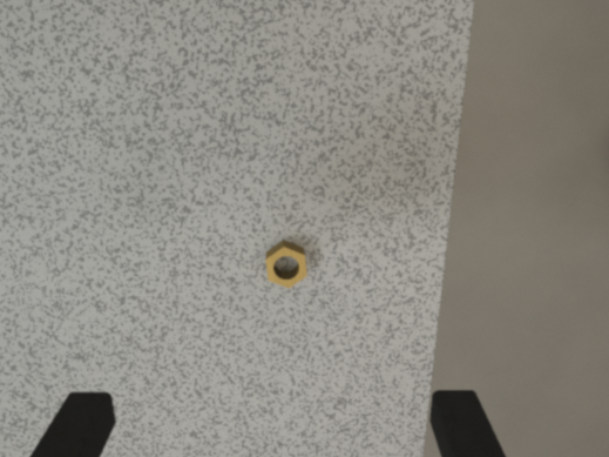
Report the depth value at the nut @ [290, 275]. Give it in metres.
0.266 m
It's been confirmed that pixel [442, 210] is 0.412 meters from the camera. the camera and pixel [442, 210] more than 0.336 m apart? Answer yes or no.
yes
